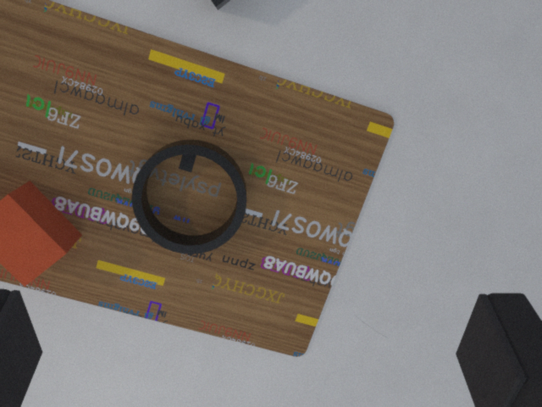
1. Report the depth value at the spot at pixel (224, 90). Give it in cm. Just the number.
41.1
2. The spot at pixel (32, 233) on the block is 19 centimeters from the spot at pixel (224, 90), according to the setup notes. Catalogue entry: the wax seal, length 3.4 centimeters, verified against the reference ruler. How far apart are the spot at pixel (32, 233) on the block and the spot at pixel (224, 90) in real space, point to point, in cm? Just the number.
19
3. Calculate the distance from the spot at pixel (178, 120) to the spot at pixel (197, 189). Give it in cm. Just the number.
6.1
